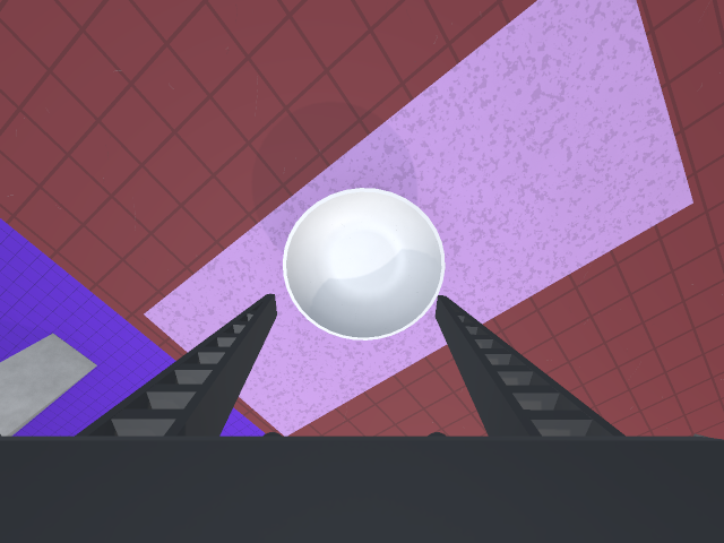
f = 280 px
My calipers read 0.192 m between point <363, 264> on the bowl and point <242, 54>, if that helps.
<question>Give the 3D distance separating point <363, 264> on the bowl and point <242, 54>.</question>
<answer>0.192 m</answer>
